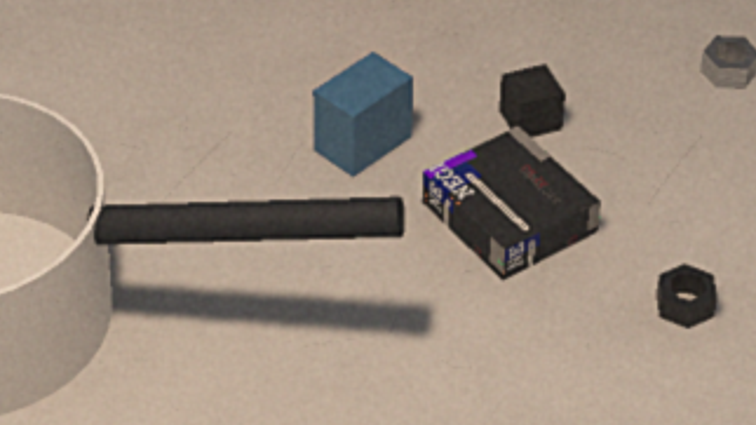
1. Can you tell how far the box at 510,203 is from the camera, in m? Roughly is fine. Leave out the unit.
1.3
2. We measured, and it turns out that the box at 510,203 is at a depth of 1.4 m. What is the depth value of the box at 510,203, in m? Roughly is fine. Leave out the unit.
1.4
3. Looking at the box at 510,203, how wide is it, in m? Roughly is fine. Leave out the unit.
0.1
